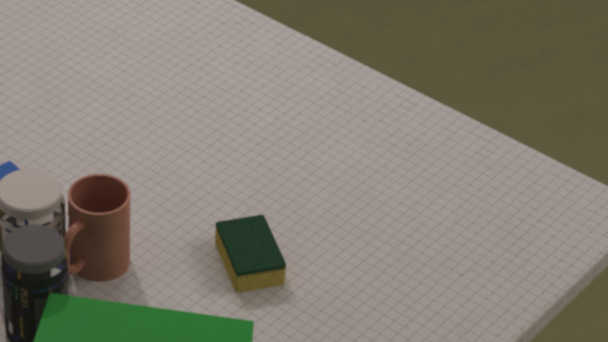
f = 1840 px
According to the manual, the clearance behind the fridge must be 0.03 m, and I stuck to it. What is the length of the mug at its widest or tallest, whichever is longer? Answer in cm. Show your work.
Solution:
Depth ≈ 201.8 cm
Edges: (96, 174), (96, 281)
Span in pixels = 281 − 174 = 107 px
True span = depth × span in pixels / focal length = 201.8 × 107 / 1840 = 11.7 cm
